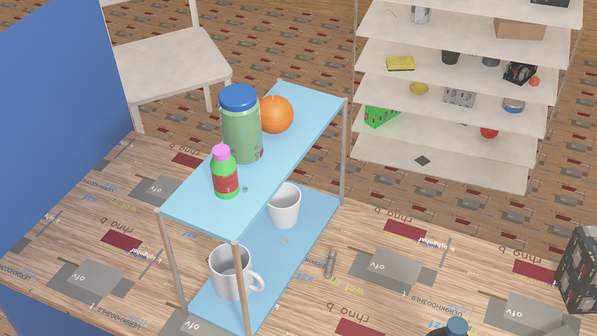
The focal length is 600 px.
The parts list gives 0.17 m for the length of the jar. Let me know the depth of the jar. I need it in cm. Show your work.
Physical span = 17.0 cm (as stated)
Endpoints: (235, 83), (247, 164)
Span in the image = sqrt((247 - 235)^2 + (164 - 83)^2) = 82 px
Distance from the camera = focal length * physical span / span in the image = 600 * 17.0 / 82 = 124.4 cm
